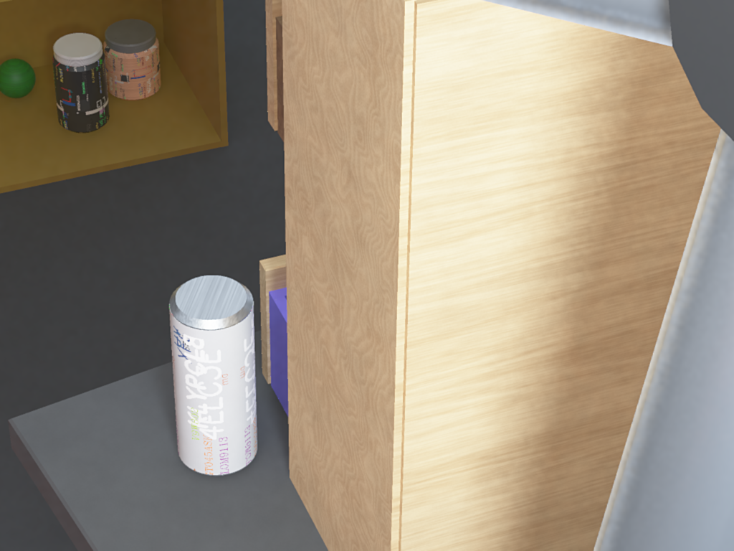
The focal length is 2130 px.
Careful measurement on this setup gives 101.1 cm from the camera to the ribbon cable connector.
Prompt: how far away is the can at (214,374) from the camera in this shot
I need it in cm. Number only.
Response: 135.2

